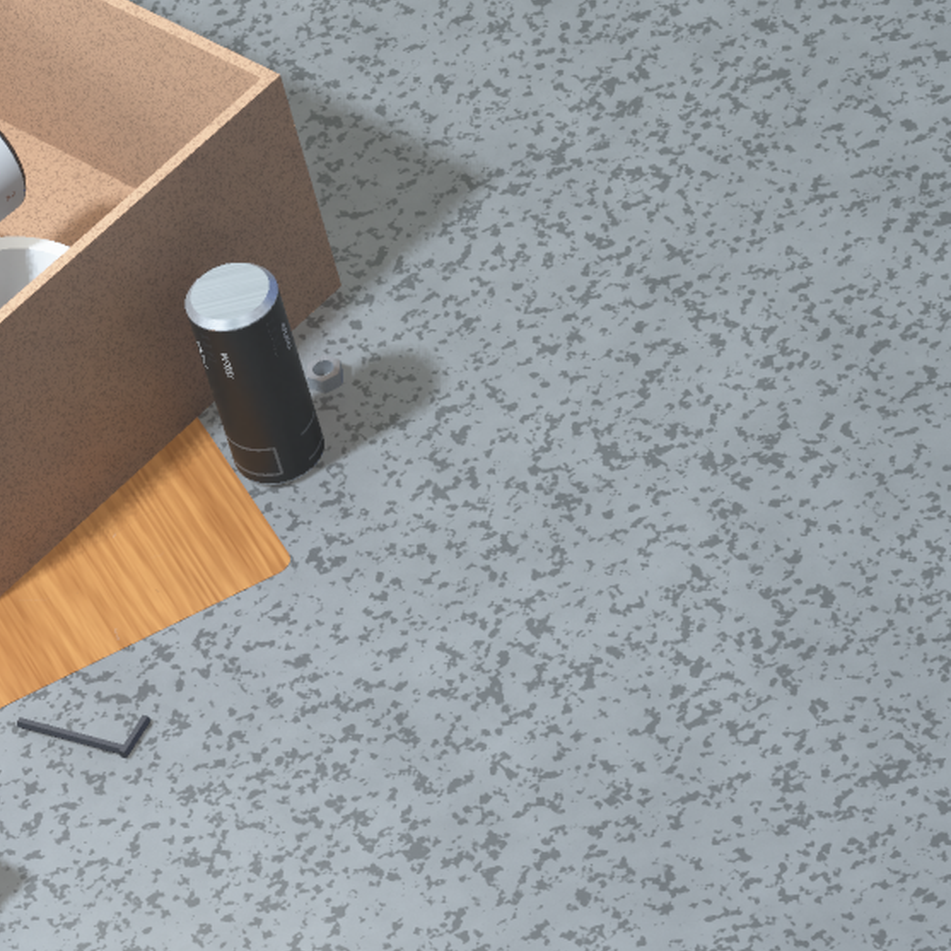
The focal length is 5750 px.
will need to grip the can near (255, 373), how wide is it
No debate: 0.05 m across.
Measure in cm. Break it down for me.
Physical size ≈ 5.0 cm, as given
So the width is 5.0 cm.
